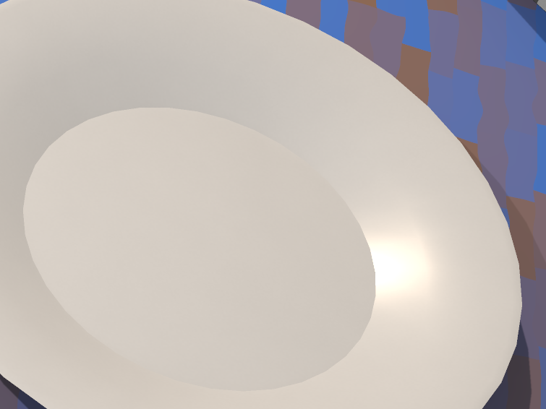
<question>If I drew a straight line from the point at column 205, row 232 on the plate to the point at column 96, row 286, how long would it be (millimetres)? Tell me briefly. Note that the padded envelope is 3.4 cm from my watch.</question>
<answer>The distance is about 44 millimeters.</answer>
